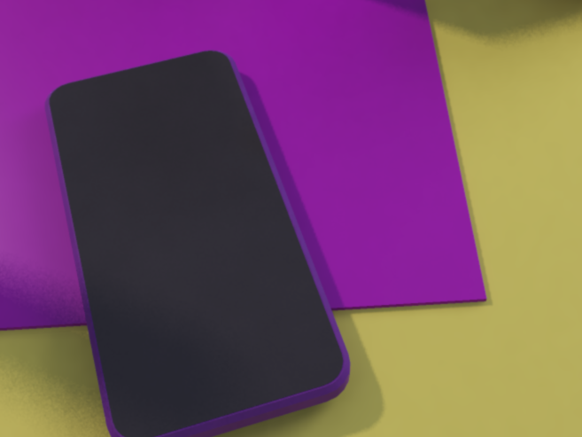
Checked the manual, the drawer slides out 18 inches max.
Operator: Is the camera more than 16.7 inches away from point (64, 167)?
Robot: No
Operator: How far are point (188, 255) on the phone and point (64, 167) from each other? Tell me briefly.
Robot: Straight-line distance, point (188, 255) on the phone to point (64, 167): 2.2 inches.
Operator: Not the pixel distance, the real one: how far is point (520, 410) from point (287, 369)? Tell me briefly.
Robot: The straight-line distance between point (520, 410) and point (287, 369) is 2.6 inches.
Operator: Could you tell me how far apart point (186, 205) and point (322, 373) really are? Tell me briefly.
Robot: The Euclidean distance from point (186, 205) to point (322, 373) measures 2.8 inches.
